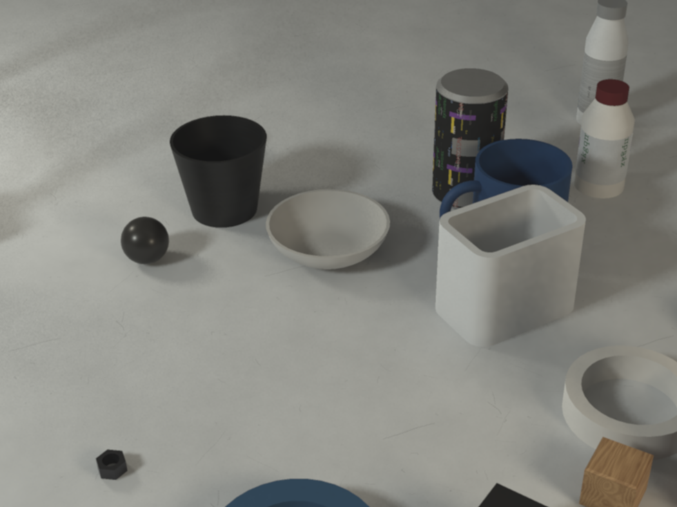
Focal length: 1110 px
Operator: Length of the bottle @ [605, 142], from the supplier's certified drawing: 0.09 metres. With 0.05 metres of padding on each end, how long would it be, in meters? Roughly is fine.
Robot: 0.19 metres
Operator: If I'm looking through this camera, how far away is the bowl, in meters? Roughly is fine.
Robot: Approximately 0.81 metres
